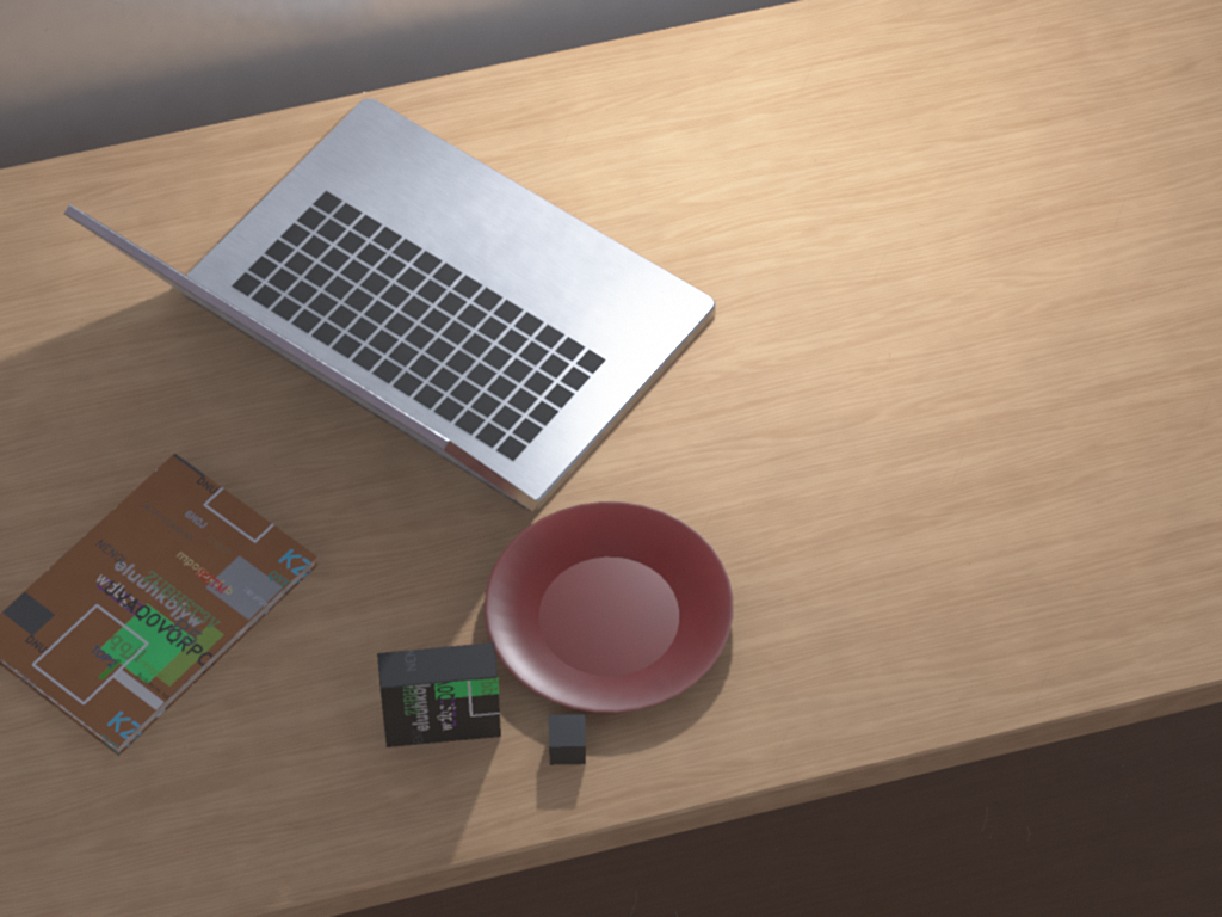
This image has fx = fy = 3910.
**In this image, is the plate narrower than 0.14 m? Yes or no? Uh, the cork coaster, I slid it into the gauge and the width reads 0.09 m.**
No.

